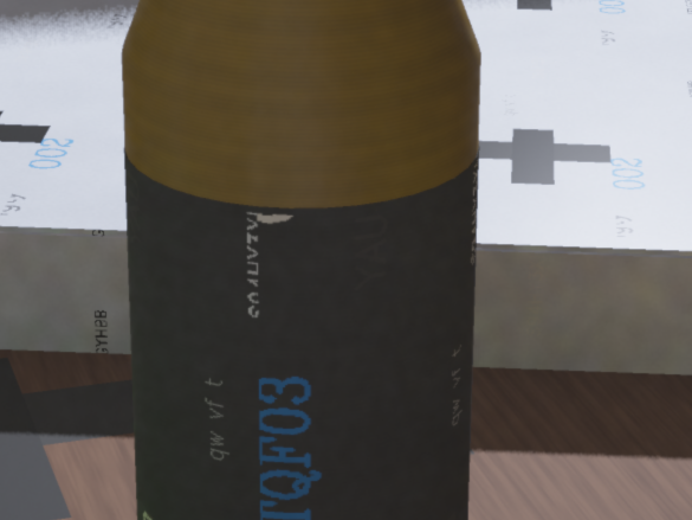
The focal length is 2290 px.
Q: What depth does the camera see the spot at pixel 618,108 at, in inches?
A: 18.2
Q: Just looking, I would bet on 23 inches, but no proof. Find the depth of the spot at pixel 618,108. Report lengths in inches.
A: 18.2
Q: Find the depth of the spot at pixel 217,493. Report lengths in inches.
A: 11.6
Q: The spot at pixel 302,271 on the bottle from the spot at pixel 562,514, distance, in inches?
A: 3.8
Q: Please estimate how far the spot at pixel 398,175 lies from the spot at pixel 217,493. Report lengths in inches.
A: 1.9
